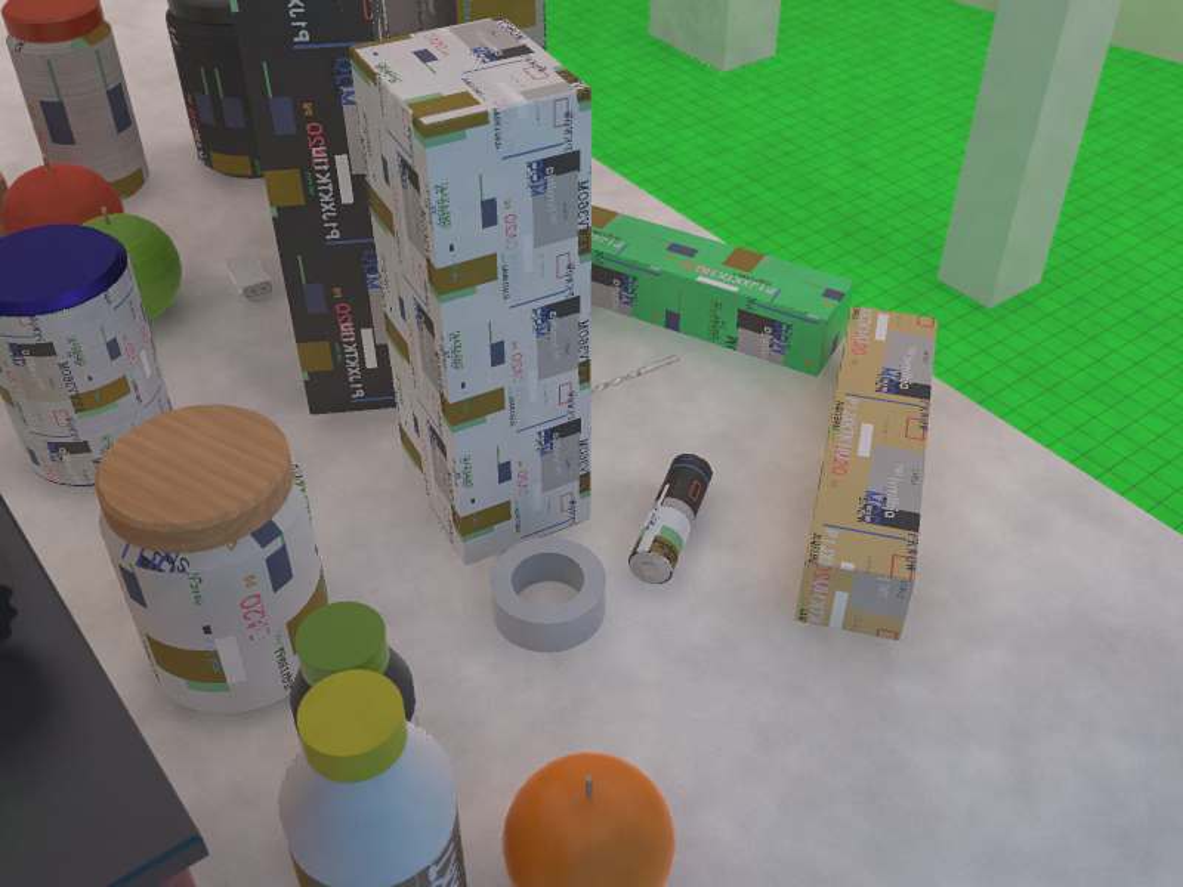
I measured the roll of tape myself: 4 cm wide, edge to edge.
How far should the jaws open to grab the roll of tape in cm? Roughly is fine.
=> That's given as 4 cm.
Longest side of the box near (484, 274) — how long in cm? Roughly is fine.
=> 19 cm.
